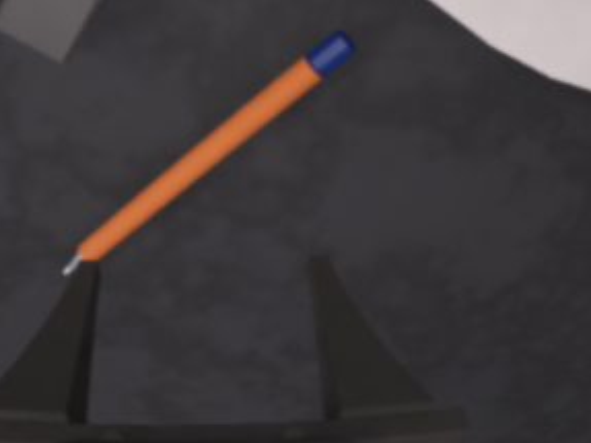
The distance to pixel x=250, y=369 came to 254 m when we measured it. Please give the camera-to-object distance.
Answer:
I think there's been a mix-up: it looks like 254 millimeters, not 254 m.
